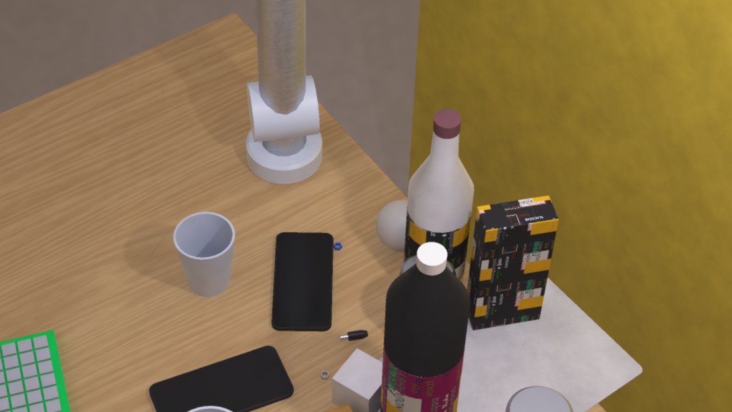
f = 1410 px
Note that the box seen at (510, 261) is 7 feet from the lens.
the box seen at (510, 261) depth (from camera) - 7 feet
